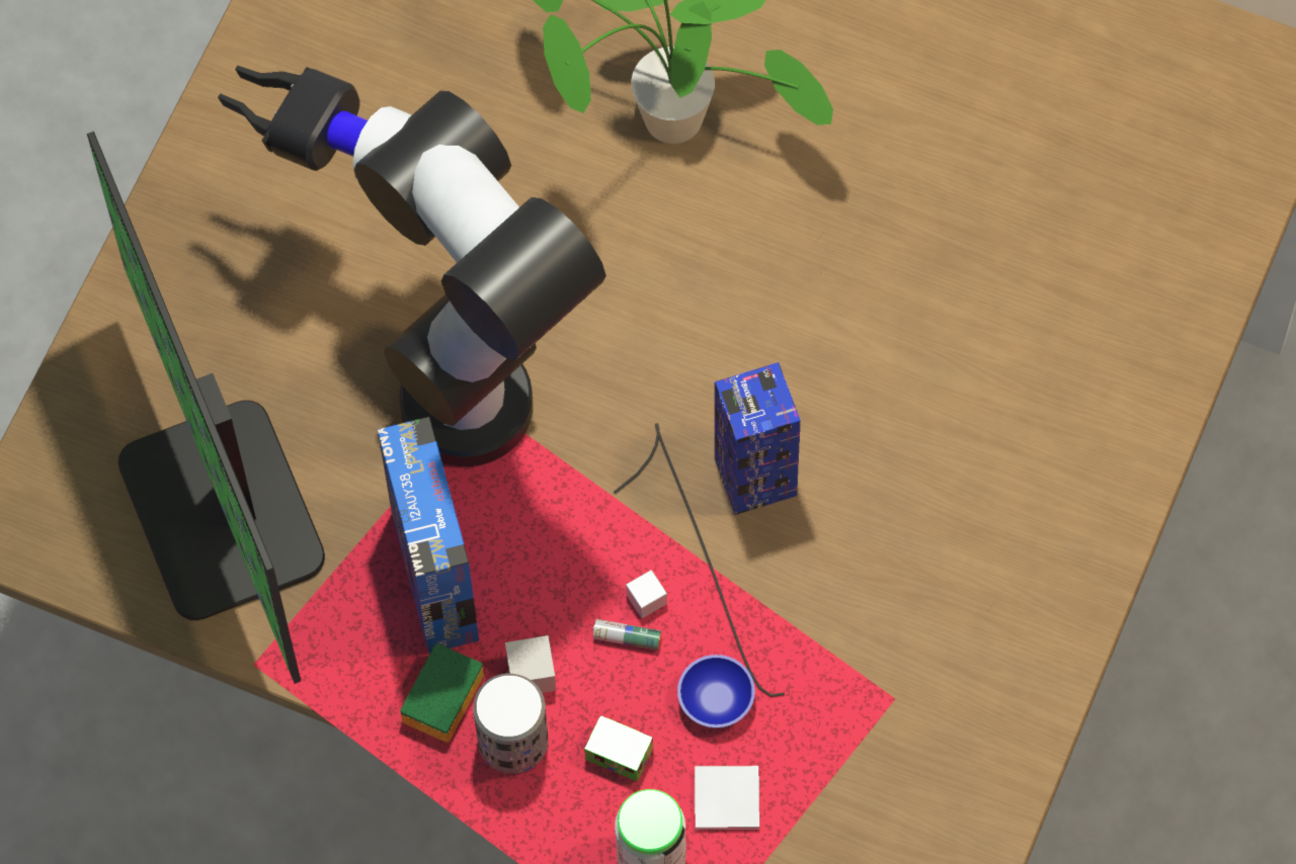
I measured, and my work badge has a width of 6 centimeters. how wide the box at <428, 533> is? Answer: Somewhere near 6 centimeters.
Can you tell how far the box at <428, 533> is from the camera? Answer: Maybe 454 centimeters.
